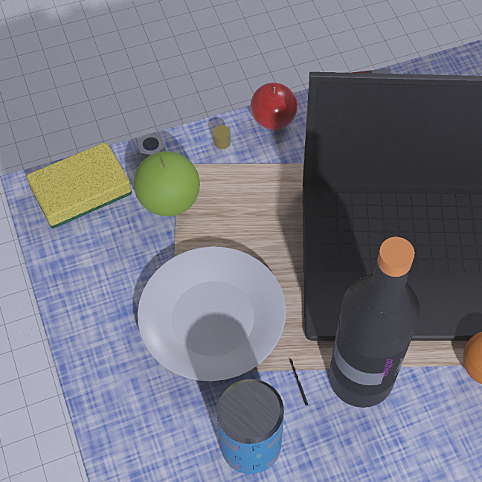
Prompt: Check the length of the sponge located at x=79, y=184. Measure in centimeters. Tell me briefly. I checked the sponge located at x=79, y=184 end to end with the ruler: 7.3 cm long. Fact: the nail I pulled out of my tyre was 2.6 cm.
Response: The span of the sponge located at x=79, y=184 along its longest direction is 7.3 cm.

